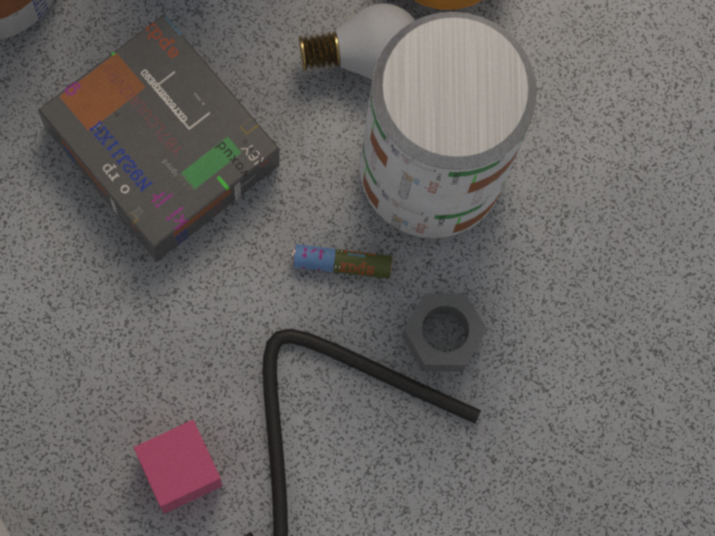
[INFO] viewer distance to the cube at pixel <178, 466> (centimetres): 83.8
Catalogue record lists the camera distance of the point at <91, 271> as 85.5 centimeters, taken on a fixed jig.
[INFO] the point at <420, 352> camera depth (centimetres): 83.6
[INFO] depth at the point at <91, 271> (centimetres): 85.5
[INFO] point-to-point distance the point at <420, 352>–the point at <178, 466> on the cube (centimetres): 11.3
